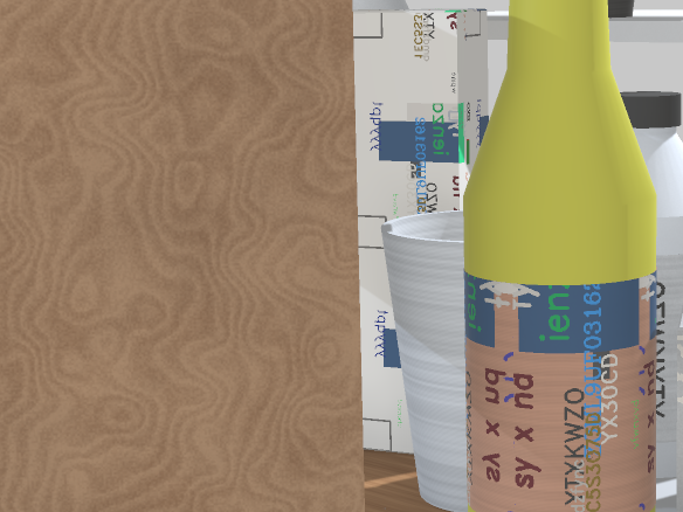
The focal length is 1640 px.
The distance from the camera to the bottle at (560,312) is 48.2 cm.
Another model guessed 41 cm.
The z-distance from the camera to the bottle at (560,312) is 48.2 cm.
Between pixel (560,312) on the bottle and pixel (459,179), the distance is 20.5 cm.
